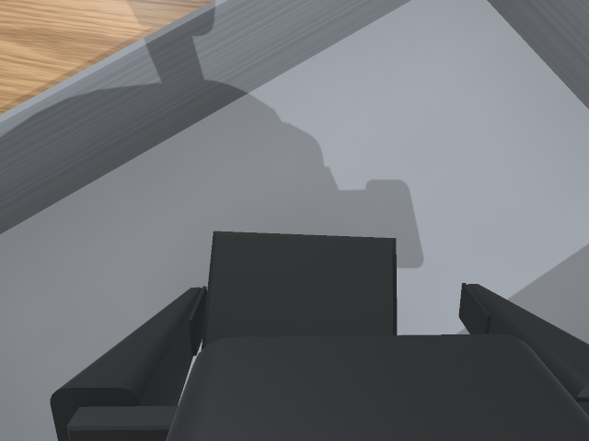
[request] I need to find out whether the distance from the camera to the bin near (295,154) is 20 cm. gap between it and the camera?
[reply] 19.5 cm.
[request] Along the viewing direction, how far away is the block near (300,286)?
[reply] 12.7 cm.
